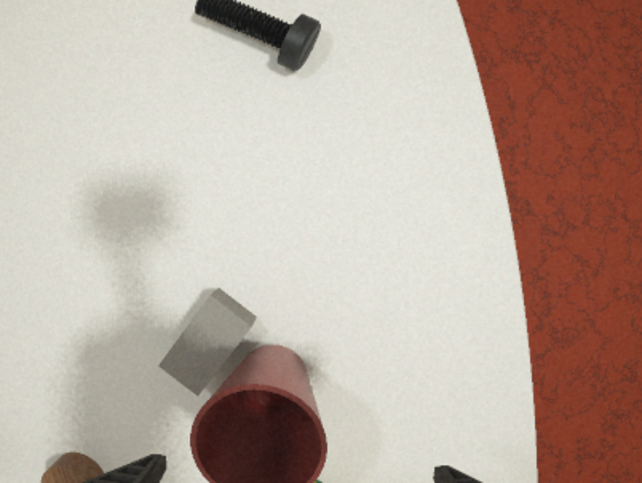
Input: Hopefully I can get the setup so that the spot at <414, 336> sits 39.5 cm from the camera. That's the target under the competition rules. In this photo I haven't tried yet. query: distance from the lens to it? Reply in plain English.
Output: The spot at <414, 336> is at a depth of 33.1 cm.
